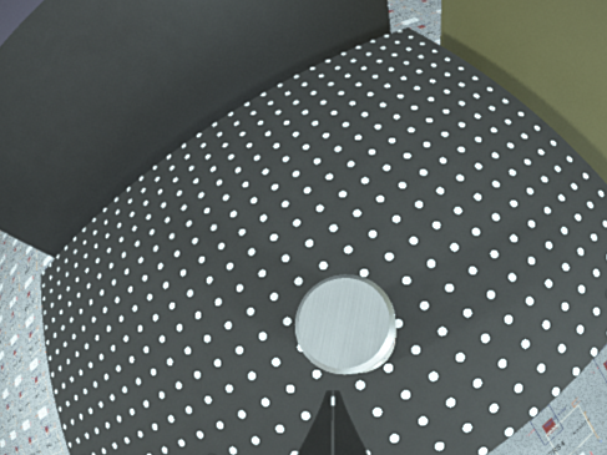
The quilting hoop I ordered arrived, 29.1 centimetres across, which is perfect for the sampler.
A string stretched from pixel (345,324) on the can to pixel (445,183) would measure 23.8 centimetres.
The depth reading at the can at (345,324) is 21 centimetres.
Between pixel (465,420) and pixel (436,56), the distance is 55.3 centimetres.
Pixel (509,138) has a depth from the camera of 35.6 centimetres.
